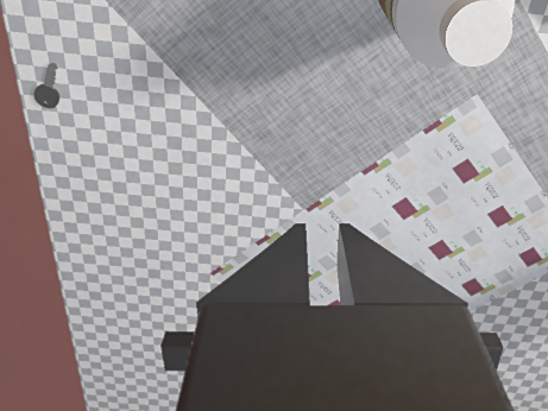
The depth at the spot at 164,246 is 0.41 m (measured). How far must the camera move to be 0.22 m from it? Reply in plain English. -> That comes to 0.19 m.
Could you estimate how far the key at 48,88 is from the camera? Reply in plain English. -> The depth at the key at 48,88 is 0.334 m.
